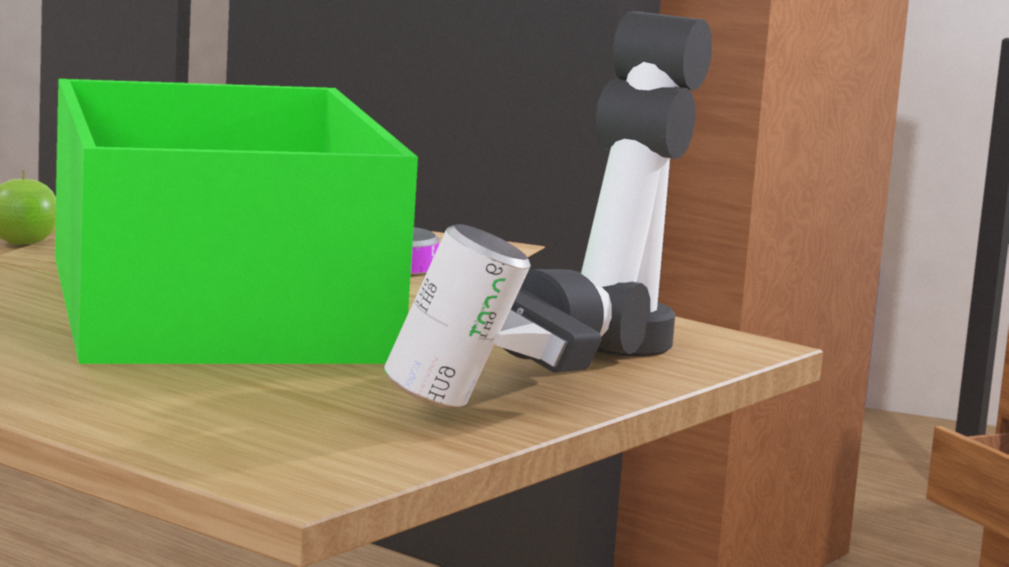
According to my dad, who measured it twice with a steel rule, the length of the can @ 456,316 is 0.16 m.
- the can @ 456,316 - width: 0.08 m
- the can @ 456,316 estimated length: 0.16 m
